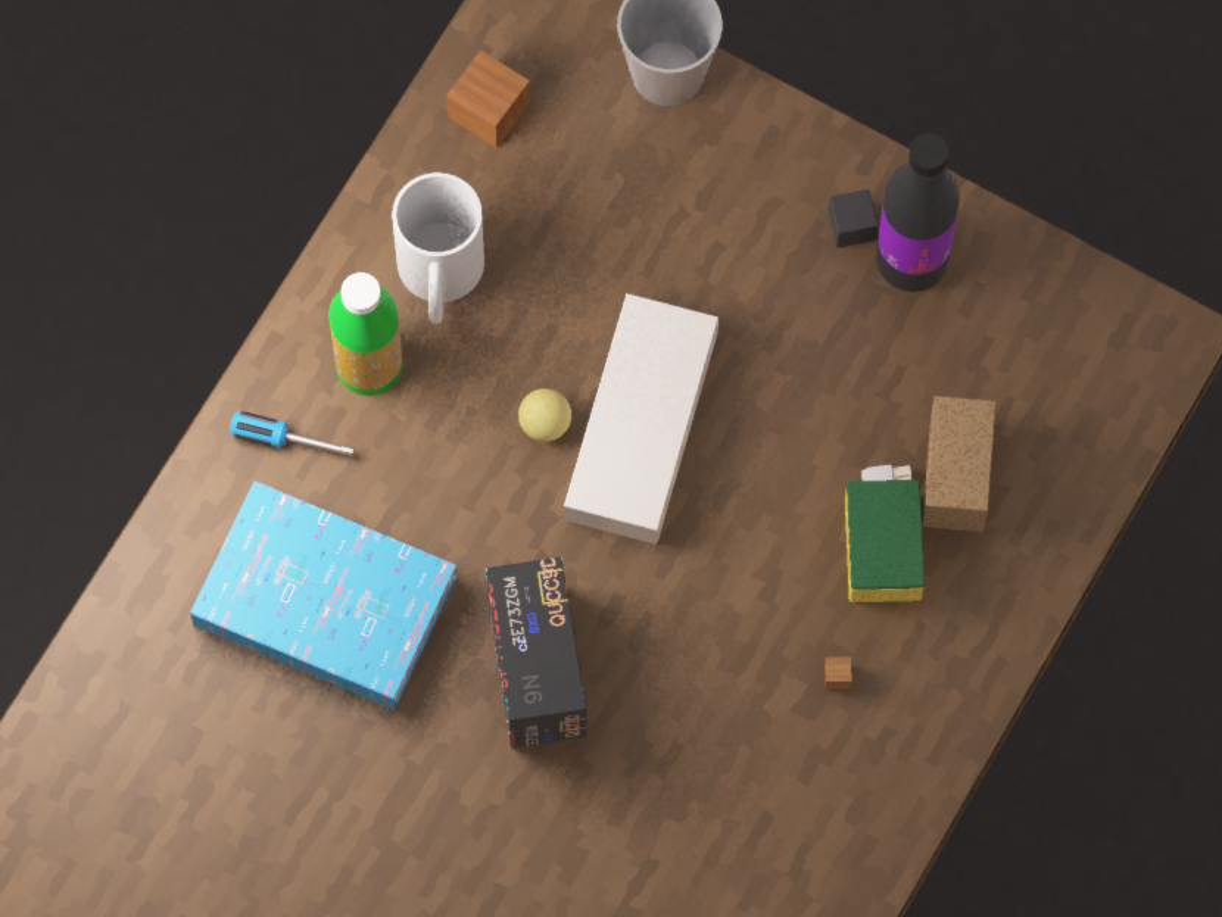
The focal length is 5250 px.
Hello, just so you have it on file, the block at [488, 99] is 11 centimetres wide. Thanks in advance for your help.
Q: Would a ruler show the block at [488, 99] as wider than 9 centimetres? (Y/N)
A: Y
